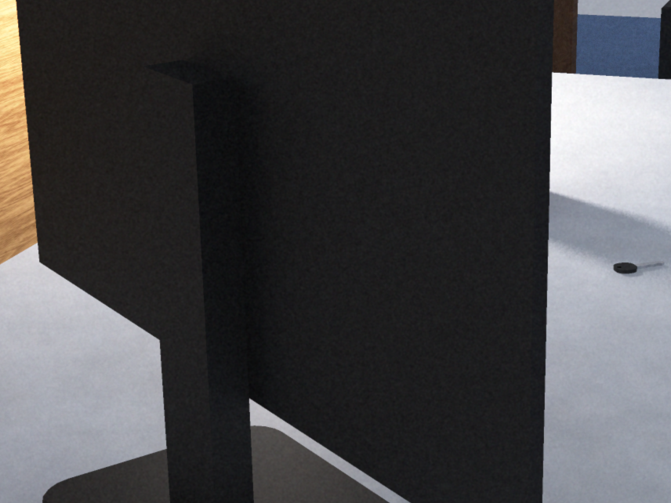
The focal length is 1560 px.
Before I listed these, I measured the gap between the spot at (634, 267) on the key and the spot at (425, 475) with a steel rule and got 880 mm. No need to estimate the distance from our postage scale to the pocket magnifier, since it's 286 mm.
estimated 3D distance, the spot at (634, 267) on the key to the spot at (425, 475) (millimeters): 880
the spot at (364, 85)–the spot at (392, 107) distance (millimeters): 30
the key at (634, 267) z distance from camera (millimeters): 1825
